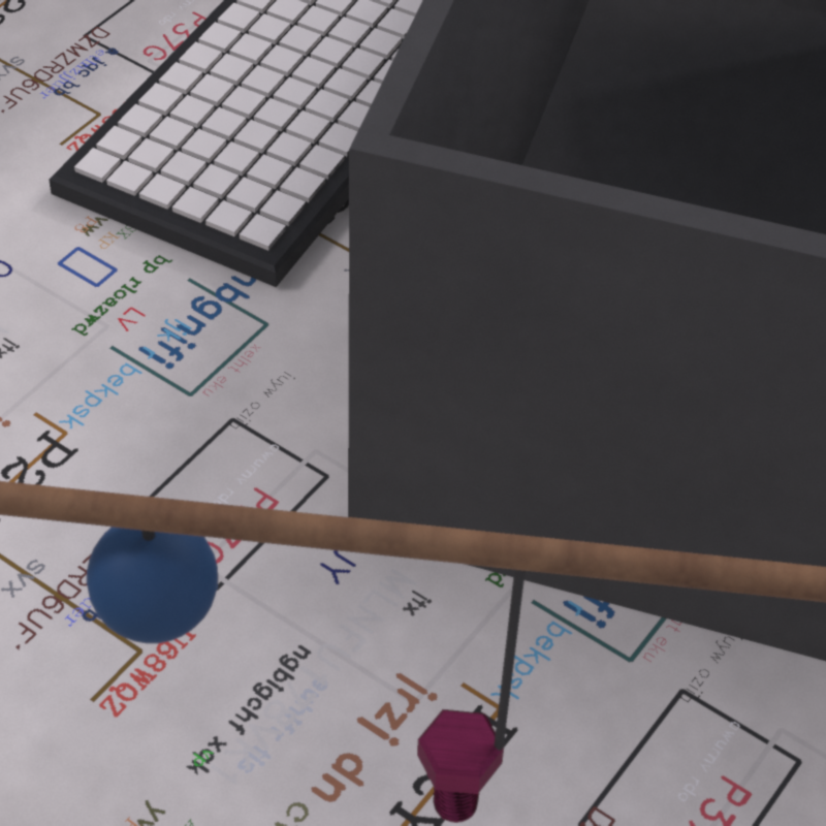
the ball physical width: 0.04 m
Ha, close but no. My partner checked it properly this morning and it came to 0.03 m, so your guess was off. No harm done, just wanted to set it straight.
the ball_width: 0.03 m
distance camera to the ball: 0.44 m
